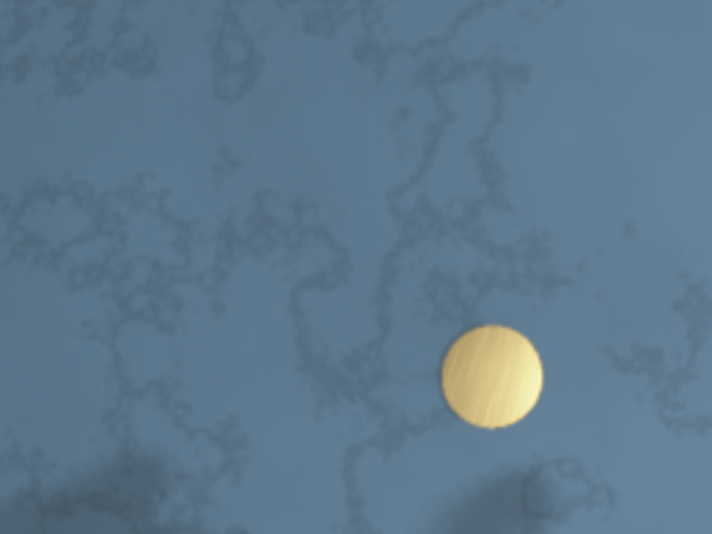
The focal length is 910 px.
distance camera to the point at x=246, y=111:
248 mm.
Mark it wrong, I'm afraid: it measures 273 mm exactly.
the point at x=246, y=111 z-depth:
273 mm.
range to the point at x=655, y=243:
225 mm.
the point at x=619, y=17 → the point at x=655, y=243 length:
63 mm.
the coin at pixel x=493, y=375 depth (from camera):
232 mm.
